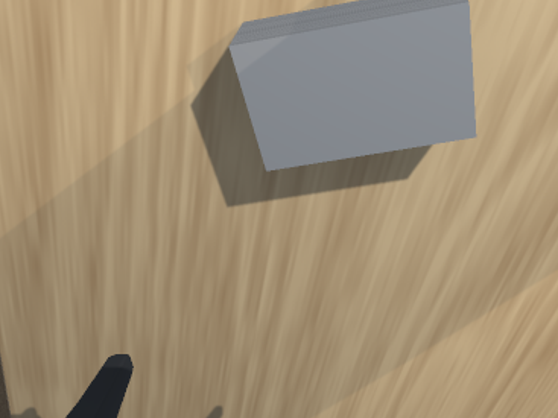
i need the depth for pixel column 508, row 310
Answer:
289 millimeters
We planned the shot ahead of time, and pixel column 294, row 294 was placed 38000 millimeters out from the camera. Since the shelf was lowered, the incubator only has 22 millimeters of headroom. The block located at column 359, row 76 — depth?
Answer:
196 millimeters
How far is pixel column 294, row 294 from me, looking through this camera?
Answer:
I think there's been a mix-up: it looks like 297 millimeters, not 38000 millimeters.
